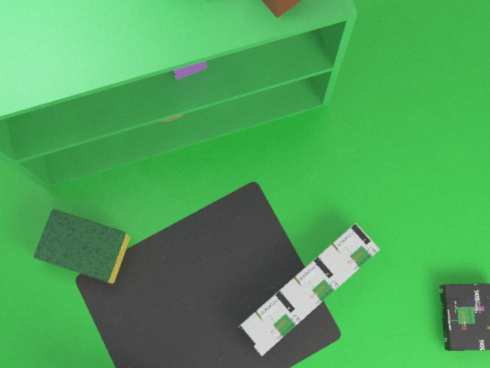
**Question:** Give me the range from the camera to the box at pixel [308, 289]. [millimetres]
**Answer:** Approximately 908 millimetres.

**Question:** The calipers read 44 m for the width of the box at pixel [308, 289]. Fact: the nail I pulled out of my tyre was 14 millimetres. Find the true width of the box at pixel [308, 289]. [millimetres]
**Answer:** I think there's been a mix-up: it looks like 44 millimetres, not 44 m.

